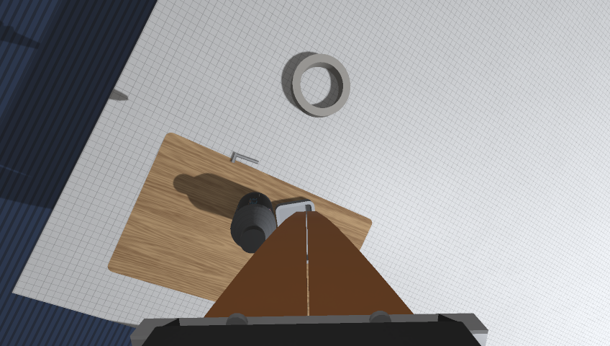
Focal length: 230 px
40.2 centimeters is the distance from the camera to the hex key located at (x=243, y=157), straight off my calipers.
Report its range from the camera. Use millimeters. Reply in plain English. Using the given value, 402 millimeters.
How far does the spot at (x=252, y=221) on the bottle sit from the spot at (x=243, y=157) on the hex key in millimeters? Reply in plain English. 144 millimeters
